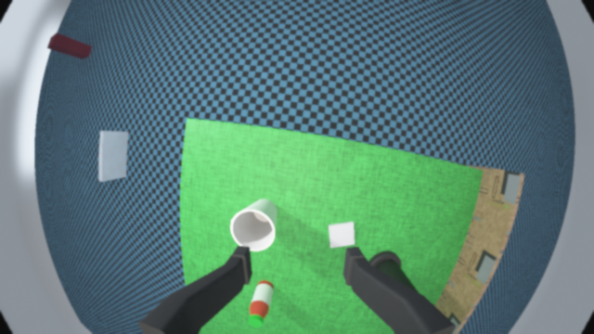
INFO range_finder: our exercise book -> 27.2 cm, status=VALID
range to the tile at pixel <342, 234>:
42.2 cm.
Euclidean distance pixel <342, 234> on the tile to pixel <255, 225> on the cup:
18.5 cm.
